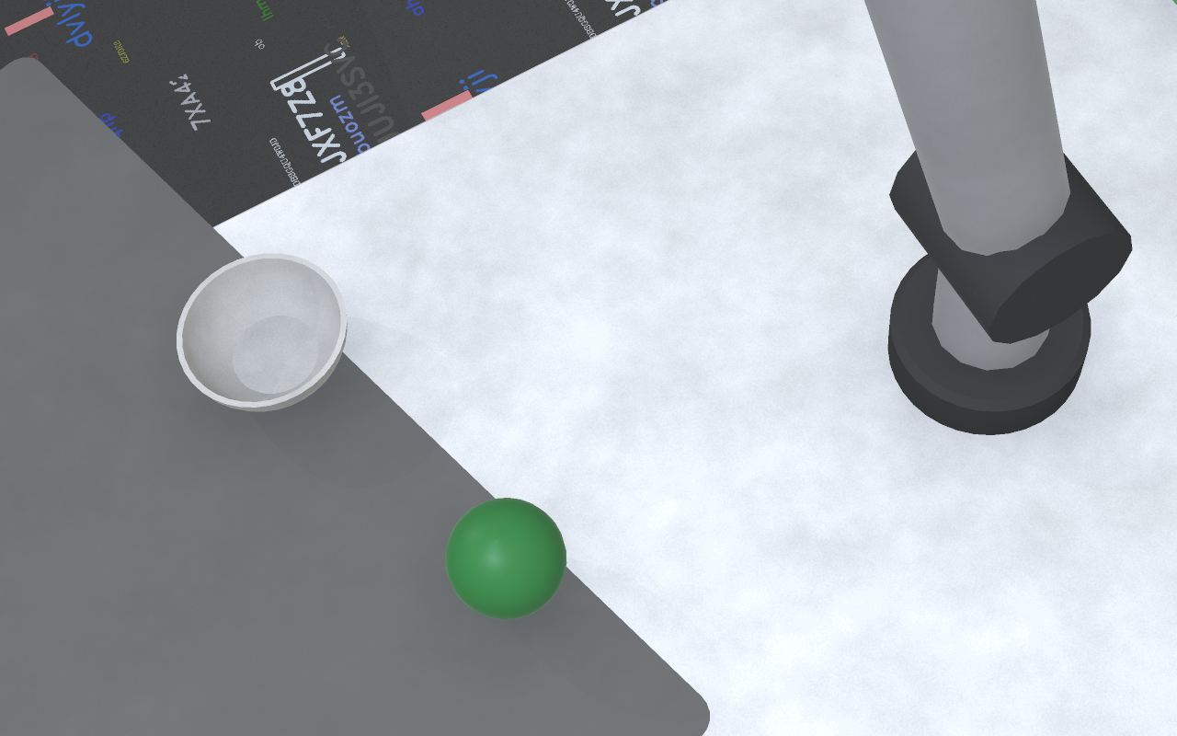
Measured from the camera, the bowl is 97.7 centimetres away.
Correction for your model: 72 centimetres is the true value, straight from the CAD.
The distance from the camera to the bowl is 72 centimetres.
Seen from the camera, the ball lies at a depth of 62.9 centimetres.
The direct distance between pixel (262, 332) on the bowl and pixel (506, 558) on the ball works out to 15.4 centimetres.
